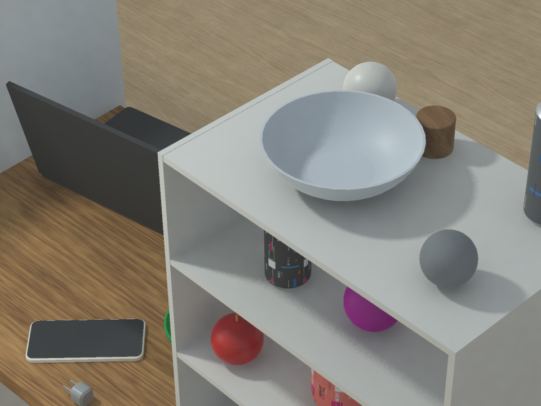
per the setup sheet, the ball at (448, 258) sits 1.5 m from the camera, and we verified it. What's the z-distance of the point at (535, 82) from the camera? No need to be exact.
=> approx. 4.1 m
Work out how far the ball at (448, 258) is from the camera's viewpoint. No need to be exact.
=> 1.5 m
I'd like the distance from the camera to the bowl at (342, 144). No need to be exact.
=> approx. 1.7 m
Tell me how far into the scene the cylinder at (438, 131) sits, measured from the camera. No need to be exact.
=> approx. 1.7 m
